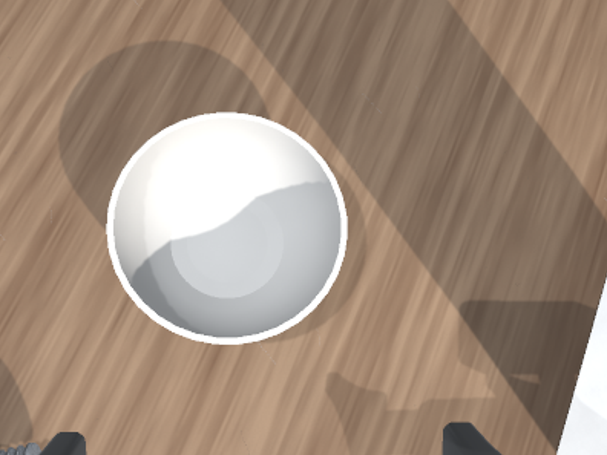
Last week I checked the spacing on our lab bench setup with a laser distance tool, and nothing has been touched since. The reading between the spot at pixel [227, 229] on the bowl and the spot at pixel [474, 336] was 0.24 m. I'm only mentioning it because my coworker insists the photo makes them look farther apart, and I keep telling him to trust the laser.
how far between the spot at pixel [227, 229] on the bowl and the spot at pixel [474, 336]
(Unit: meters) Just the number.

0.24

